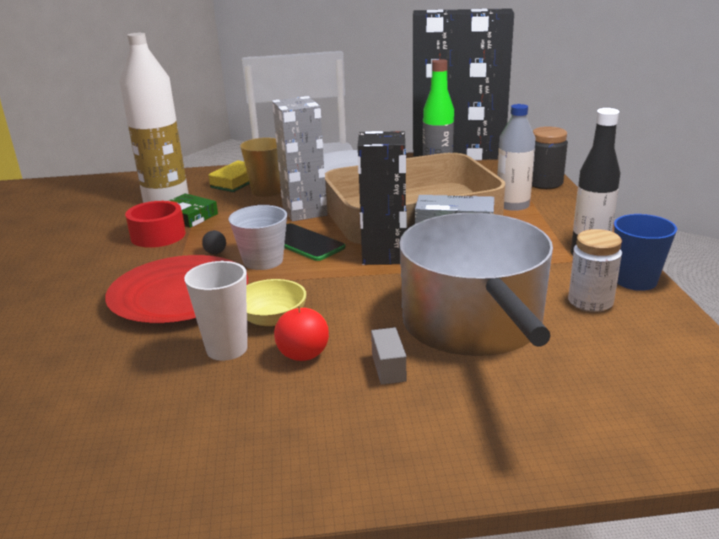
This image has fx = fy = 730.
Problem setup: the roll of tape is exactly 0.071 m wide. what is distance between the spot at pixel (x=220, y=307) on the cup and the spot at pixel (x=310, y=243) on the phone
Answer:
0.278 m
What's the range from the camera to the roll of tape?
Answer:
0.97 m
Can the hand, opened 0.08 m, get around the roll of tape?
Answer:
yes
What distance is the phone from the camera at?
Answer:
0.964 m
